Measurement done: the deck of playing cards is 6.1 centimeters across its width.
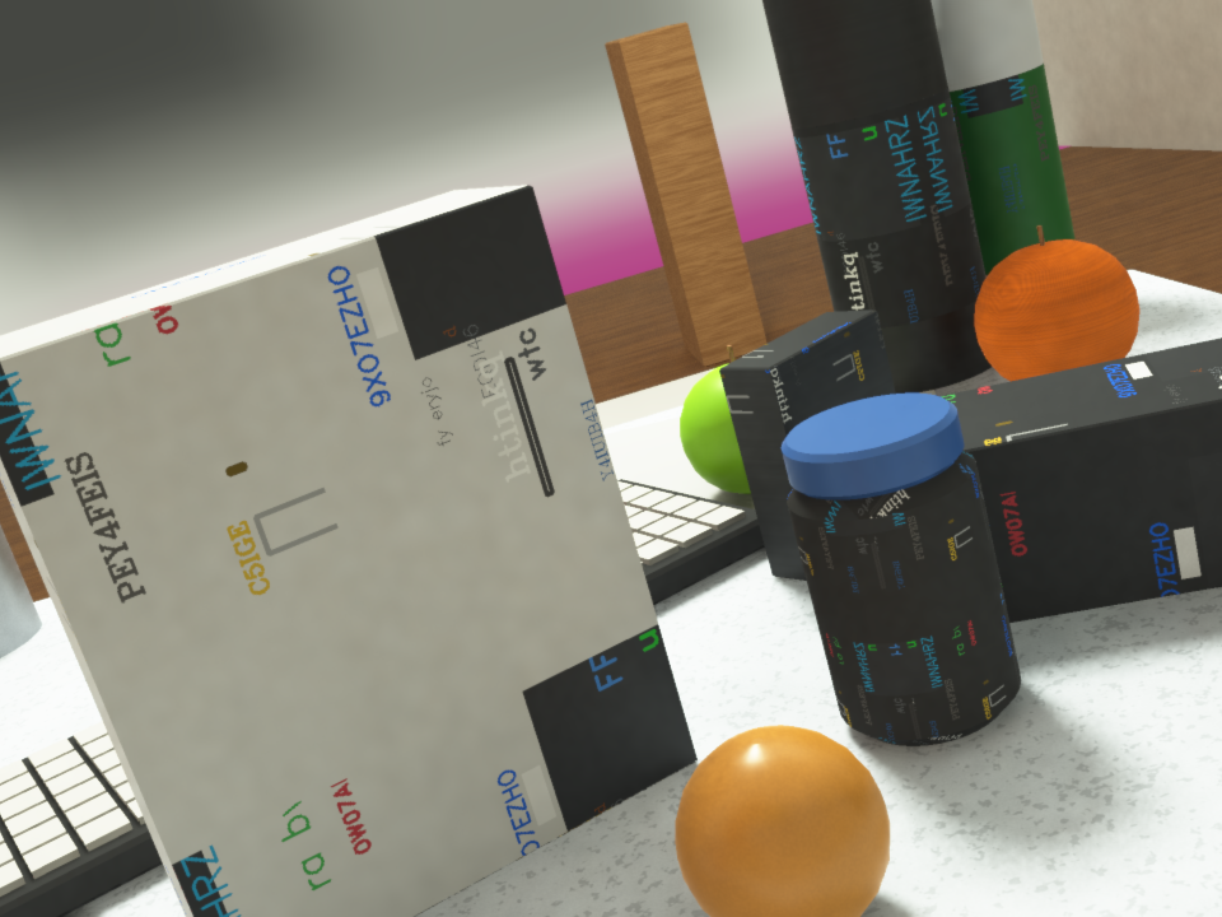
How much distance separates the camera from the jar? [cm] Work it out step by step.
Real size ≈ 5.8 cm
Edge pixels: (809, 594), (993, 548)
Size in the image = √((993 - 809)² + (594 - 548)²) = 190 px
Focal length ≈ 1440 px
Depth = focal length × real size / size in the image = 1440 × 5.8 / 190 = 44.0 cm
